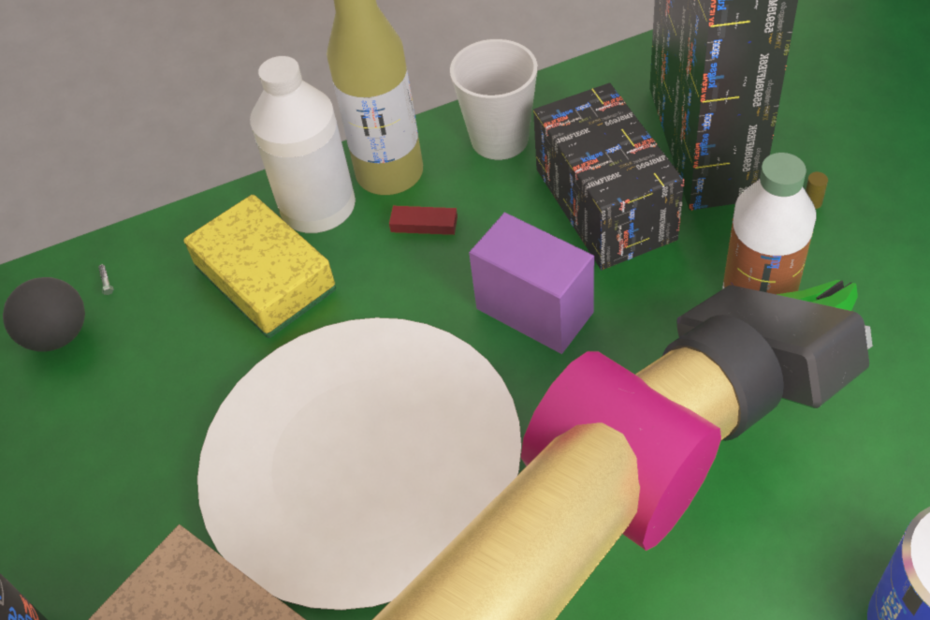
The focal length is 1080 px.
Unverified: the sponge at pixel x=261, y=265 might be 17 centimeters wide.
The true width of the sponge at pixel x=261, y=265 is 7 centimeters.
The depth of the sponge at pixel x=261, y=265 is 84 centimeters.
